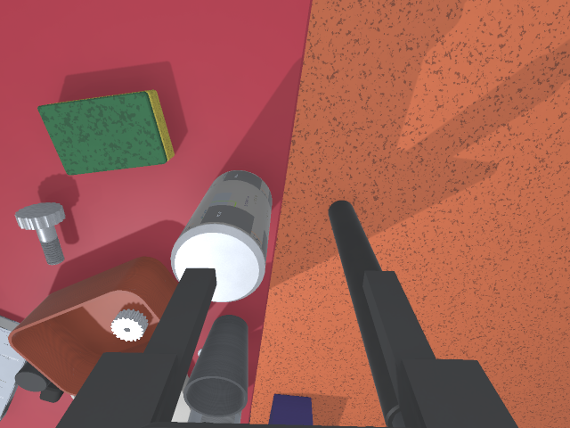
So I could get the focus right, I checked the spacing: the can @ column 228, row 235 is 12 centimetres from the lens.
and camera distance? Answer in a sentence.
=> The answer is 12 centimetres.
